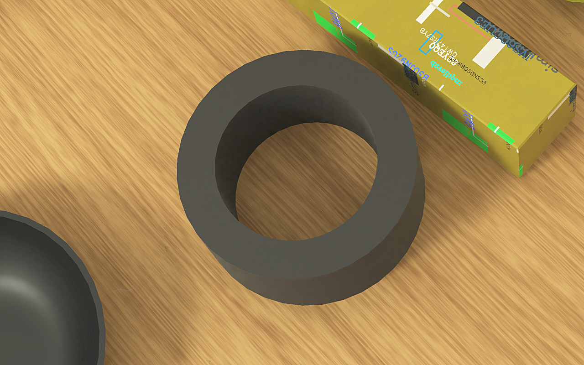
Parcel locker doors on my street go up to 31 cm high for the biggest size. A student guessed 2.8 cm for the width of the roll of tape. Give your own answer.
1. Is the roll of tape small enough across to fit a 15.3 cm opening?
Yes
